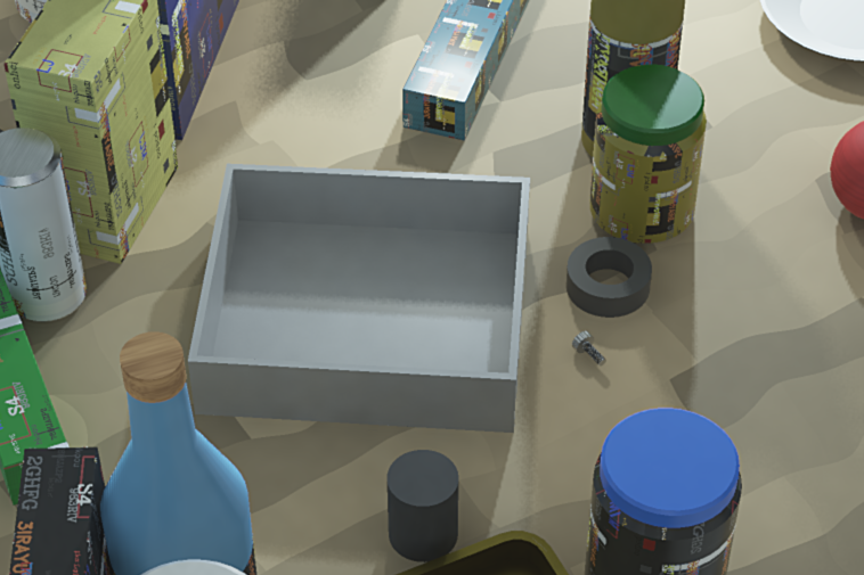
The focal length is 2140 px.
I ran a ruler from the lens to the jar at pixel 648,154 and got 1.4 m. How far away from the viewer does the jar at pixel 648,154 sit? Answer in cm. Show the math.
Depth = 140.0 cm (your figure)
So the depth is 140.0 cm.
